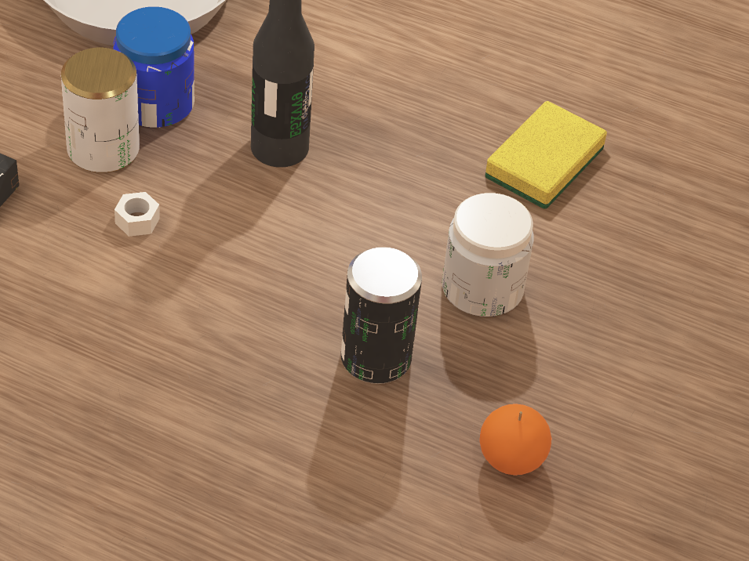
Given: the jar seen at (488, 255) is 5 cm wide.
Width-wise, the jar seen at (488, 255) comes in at 5 cm.
